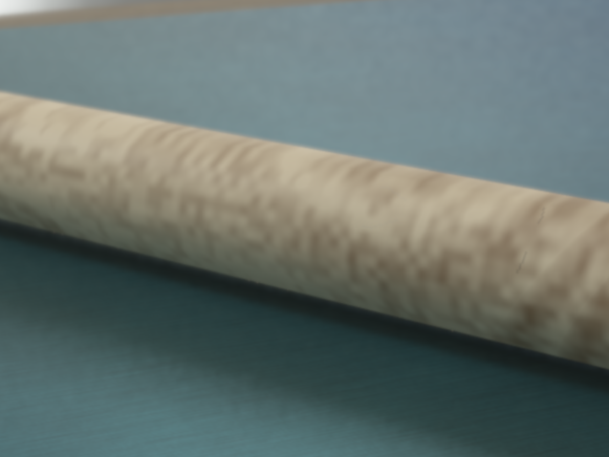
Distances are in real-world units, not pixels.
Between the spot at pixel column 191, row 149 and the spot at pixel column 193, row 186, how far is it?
0.8cm.
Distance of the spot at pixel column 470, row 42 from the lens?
48.6cm.
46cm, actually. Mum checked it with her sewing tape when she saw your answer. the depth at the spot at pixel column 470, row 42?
46cm.
